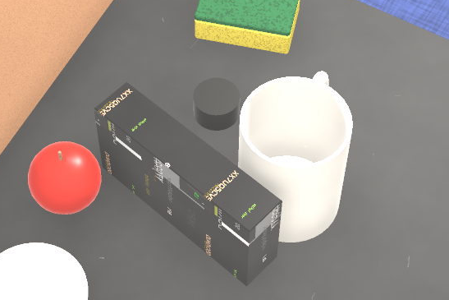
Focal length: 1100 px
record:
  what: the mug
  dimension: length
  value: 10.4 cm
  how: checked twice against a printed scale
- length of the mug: 10.4 cm
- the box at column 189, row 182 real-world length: 14.1 cm
